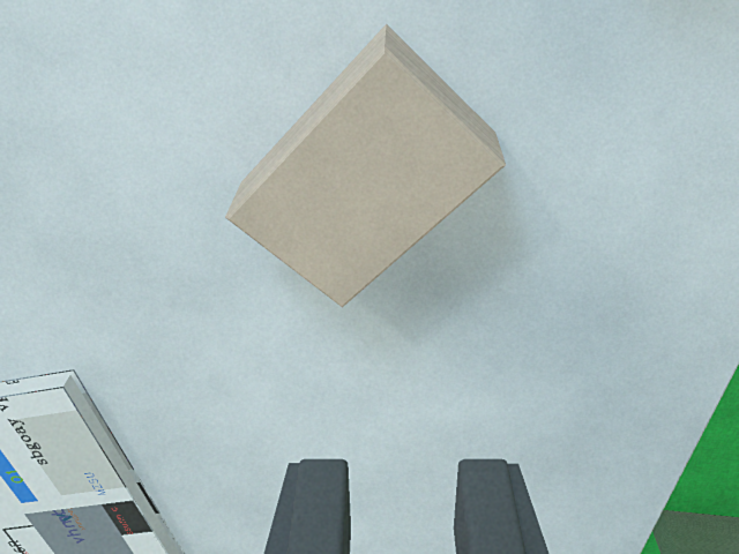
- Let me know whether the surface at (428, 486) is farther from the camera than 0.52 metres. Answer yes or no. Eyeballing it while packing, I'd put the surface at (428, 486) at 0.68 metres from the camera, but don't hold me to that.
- no
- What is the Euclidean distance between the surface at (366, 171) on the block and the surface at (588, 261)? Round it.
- around 0.1 metres
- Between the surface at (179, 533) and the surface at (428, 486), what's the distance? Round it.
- around 0.13 metres
